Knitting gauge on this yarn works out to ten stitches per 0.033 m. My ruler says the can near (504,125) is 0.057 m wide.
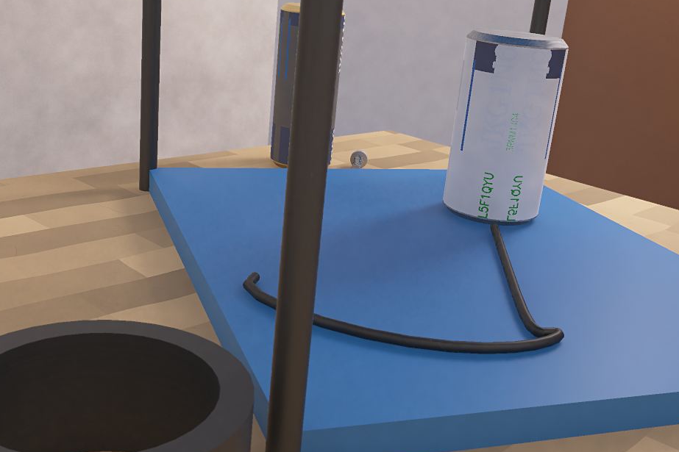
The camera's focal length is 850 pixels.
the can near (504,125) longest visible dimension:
0.112 m
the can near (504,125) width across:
0.057 m
